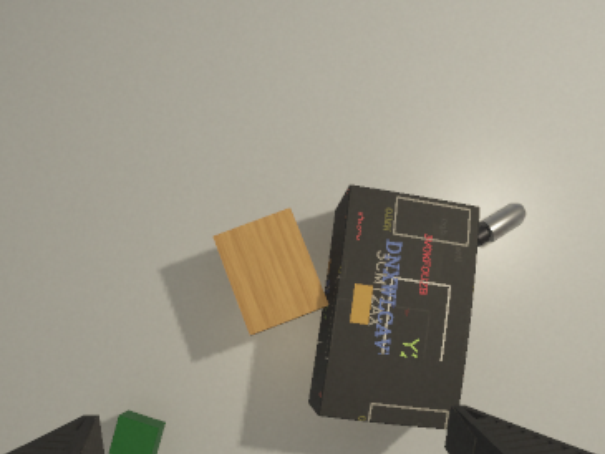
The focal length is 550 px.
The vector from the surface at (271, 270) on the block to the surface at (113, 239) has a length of 138 millimetres.
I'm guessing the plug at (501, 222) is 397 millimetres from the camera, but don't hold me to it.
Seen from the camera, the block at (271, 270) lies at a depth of 356 millimetres.
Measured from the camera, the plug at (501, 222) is 415 millimetres away.
